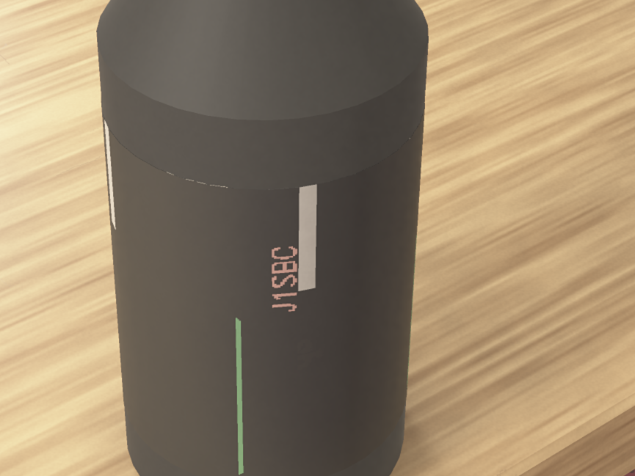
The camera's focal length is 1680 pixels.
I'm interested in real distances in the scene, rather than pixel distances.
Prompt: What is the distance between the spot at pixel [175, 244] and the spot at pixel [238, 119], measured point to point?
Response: 37 mm.

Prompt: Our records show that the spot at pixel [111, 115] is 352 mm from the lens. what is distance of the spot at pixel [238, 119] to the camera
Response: 329 mm.

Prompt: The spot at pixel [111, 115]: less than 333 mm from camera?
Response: Nope.

